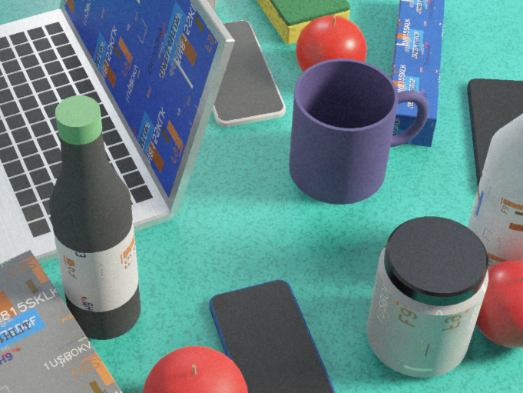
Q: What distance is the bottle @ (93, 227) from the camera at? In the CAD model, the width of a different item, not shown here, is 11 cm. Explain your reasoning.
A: True size ≈ 5.8 cm
Opposite edges: (52, 221), (131, 213)
Size in the image = √((131 − 52)² + (221 − 213)²) = 79 px
Focal length ≈ 1080 px
Distance from the camera = focal length × true size / size in the image = 1080 × 5.8 / 79 = 79.3 cm
